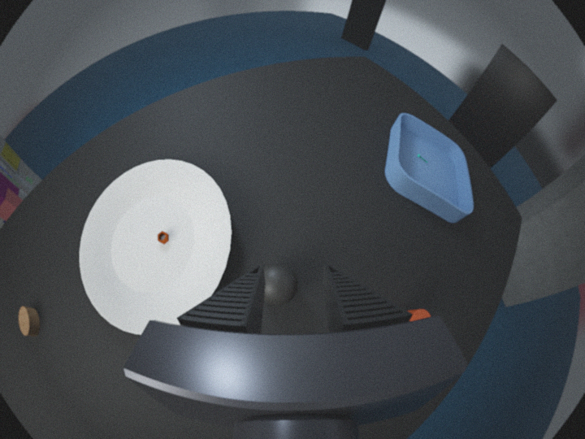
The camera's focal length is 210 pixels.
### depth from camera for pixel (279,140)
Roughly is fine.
About 30 cm.

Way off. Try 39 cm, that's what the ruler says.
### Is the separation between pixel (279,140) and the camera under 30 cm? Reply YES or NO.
NO.

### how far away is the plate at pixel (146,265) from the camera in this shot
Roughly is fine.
About 26 cm.

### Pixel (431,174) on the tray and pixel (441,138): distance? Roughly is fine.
About 14 cm.

